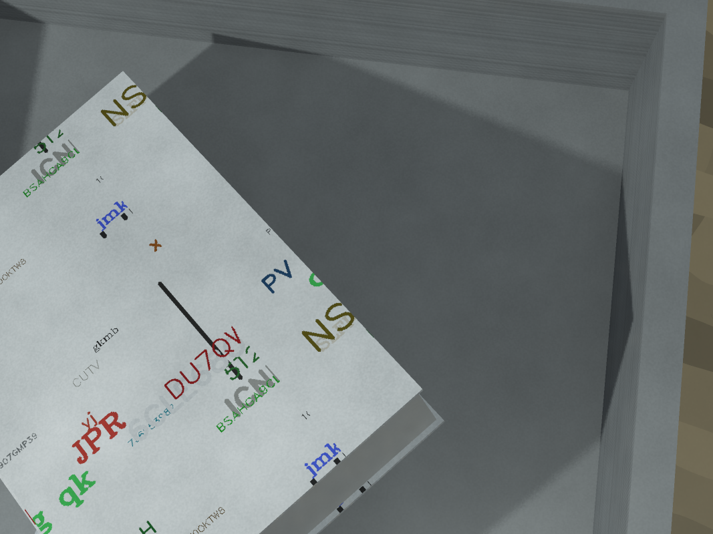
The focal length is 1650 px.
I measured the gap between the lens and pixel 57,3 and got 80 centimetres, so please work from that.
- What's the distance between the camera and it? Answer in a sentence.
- That's 80 centimetres.
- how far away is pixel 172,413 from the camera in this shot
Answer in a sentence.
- It's 68 centimetres away.
